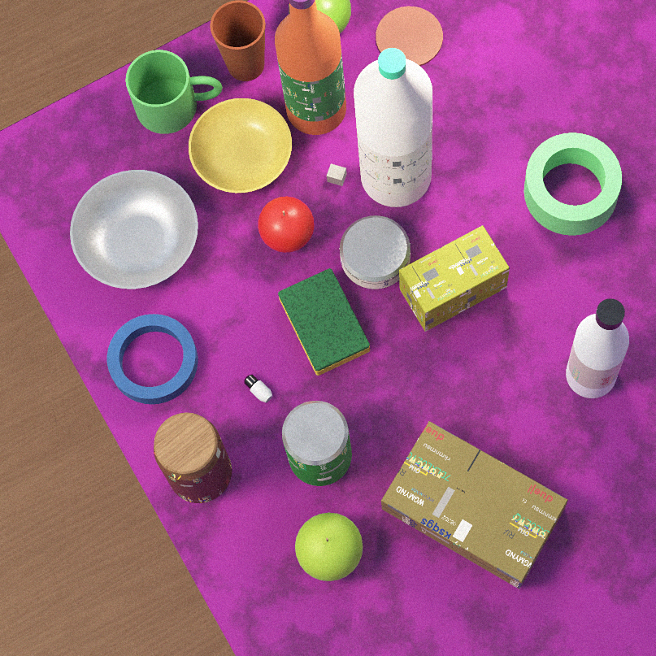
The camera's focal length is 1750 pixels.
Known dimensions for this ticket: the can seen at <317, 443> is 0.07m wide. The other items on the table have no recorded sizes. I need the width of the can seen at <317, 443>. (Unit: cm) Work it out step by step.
Physical span: about 7.0 cm (as stated)
Answer: 7.0 cm
